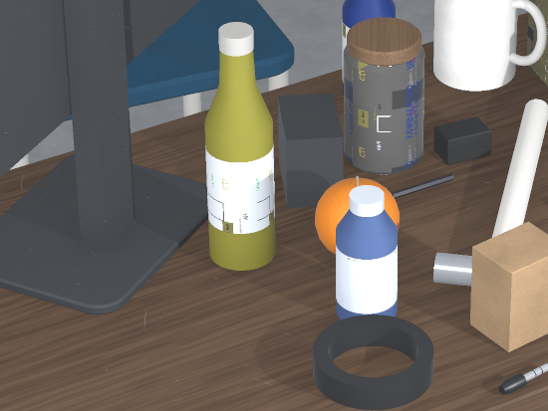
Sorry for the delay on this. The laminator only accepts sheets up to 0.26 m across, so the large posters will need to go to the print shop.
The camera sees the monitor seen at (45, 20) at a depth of 2.12 m.
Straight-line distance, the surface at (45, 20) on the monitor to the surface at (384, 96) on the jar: 0.36 m.
